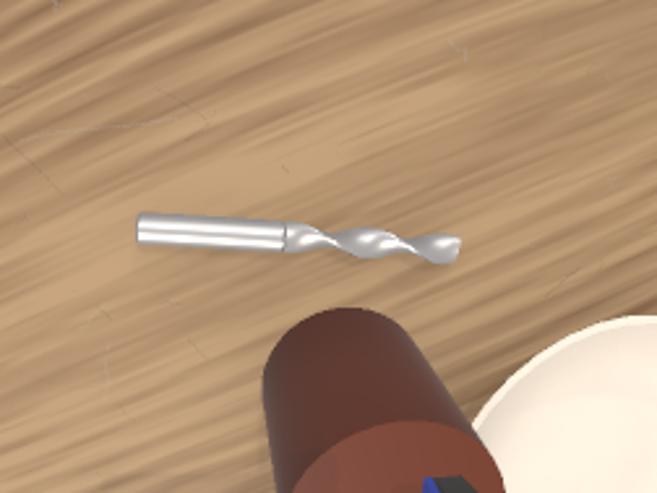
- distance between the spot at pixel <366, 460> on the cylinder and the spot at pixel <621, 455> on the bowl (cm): 15.4
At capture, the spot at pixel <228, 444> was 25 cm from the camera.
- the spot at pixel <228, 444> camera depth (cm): 25
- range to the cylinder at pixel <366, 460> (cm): 16.7
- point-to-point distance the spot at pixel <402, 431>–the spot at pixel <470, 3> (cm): 13.5
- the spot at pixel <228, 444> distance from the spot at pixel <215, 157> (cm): 9.7
